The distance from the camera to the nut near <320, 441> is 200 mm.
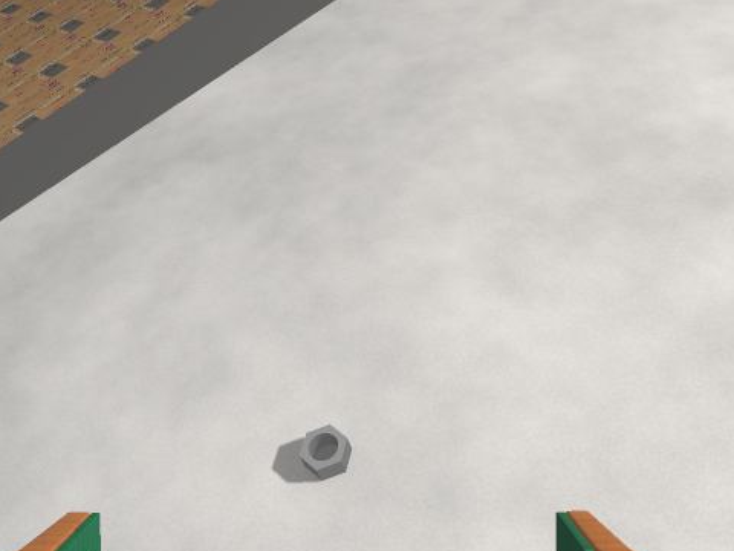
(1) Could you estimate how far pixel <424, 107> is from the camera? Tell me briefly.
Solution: 311 mm.
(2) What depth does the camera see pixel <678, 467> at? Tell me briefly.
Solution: 178 mm from the camera.
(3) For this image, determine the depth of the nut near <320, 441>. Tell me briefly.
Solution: The camera is 200 mm from the nut near <320, 441>.
